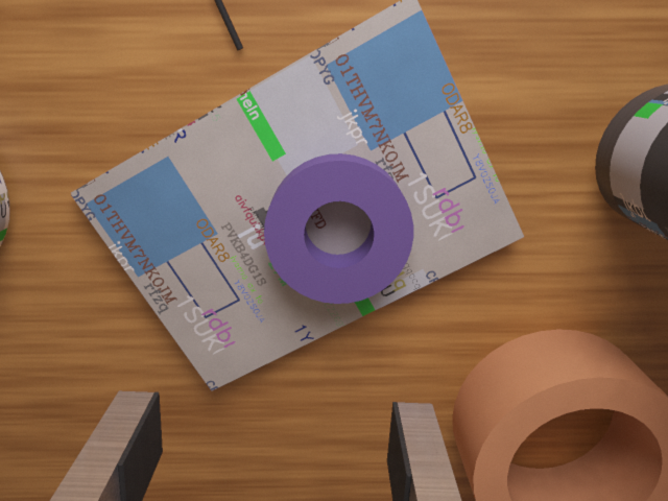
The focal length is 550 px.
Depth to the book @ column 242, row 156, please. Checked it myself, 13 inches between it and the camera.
13 inches from the camera.
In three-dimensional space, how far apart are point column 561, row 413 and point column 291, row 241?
7.6 inches
